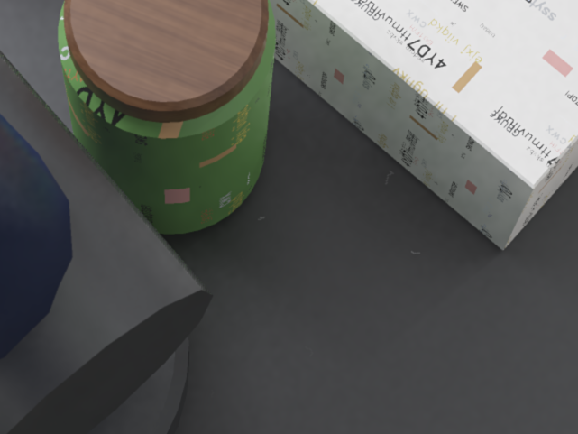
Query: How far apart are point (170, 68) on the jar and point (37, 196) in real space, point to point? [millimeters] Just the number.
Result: 109
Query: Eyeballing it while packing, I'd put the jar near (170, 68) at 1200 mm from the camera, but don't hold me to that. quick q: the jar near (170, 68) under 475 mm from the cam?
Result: No.
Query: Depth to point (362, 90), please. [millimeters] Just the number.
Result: 783
